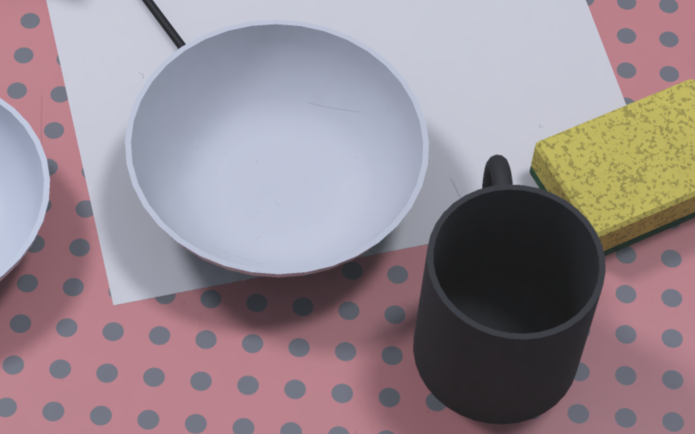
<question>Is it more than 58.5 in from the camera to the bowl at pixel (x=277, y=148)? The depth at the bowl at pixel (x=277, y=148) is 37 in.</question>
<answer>No</answer>
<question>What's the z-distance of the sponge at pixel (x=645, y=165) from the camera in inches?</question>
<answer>36.2</answer>
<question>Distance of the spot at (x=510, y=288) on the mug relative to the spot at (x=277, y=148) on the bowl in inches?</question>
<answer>4.9</answer>
